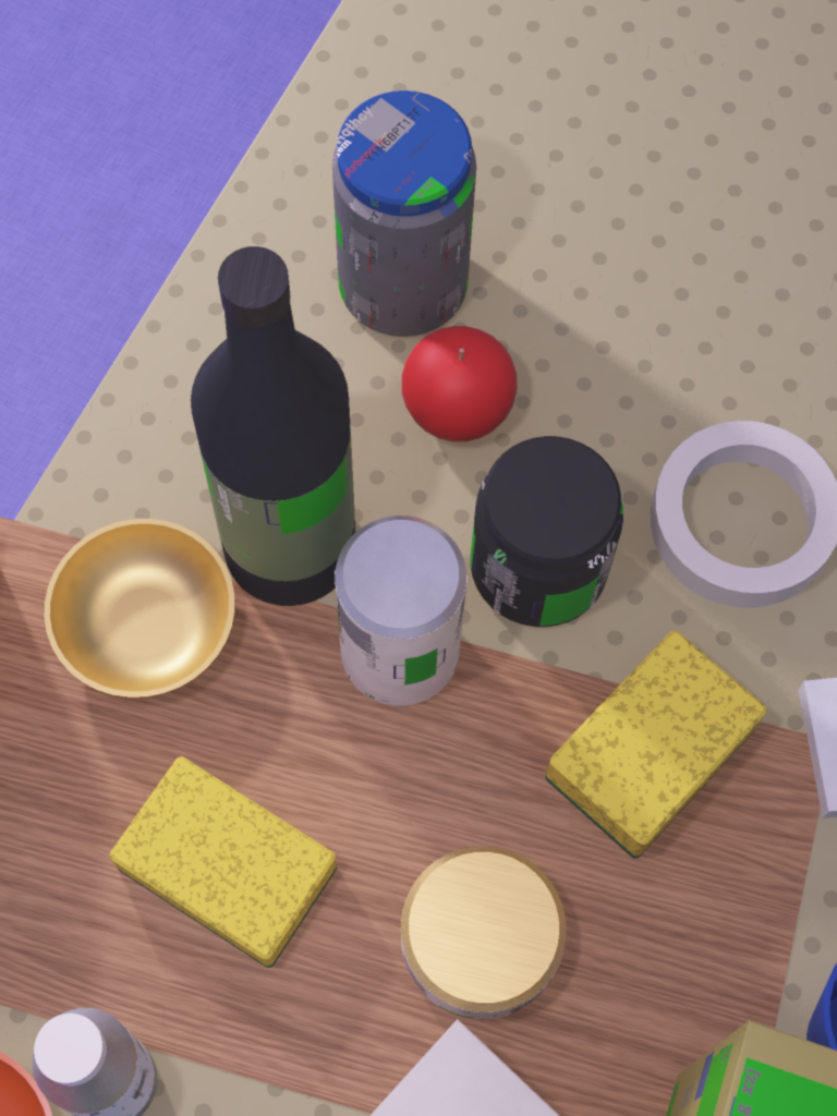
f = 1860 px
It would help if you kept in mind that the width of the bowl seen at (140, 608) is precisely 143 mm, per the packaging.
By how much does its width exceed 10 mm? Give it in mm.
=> 133
